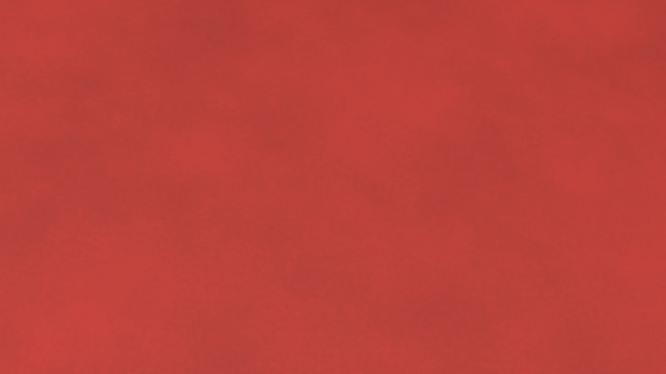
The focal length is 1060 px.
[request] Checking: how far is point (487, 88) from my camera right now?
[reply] 26.6 cm.
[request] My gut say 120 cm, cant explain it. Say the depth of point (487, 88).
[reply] 26.6 cm.
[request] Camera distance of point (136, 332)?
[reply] 19.5 cm.
